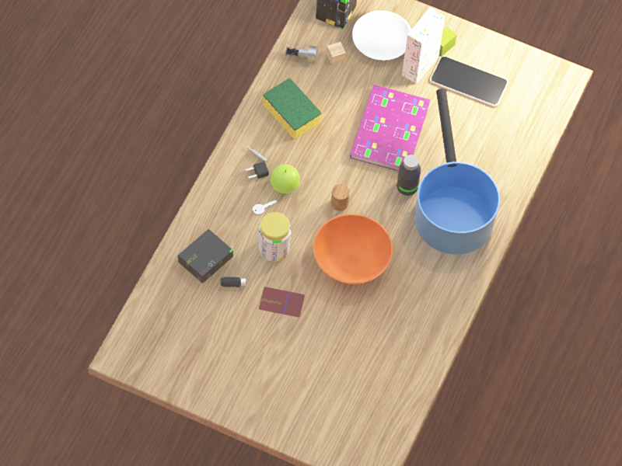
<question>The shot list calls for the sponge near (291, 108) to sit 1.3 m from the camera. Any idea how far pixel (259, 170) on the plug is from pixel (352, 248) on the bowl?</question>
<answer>I get 0.26 m.</answer>
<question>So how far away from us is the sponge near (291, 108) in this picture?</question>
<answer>Around 4.82 m.</answer>
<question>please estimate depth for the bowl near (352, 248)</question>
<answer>Looks like 4.7 m.</answer>
